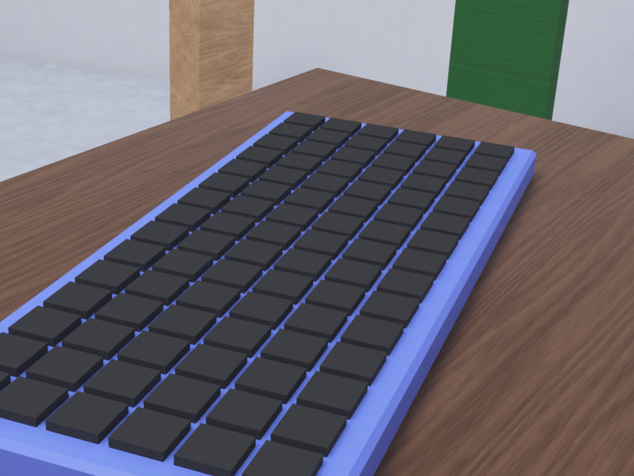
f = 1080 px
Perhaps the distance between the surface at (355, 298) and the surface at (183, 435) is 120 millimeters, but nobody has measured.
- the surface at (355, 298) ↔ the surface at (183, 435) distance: 93 millimeters.
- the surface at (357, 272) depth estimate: 377 millimeters.
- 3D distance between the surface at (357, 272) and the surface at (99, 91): 3457 millimeters.
